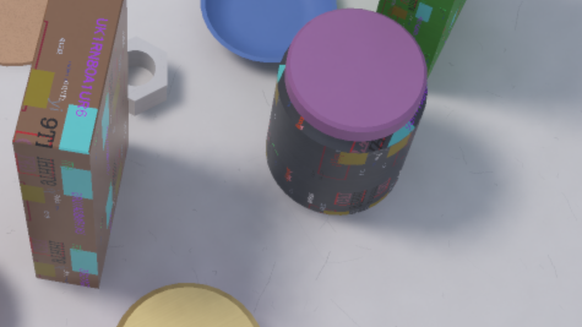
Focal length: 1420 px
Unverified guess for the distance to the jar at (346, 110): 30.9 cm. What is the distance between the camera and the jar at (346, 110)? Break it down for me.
Physical size ≈ 7.8 cm
Edge pixels: (273, 97), (417, 126)
Apparent size = sqrt((417 - 273)^2 + (126 - 97)^2) = 147 px
Depth = focal length * physical size / apparent size = 1420 * 7.8 / 147 = 75.3 cm
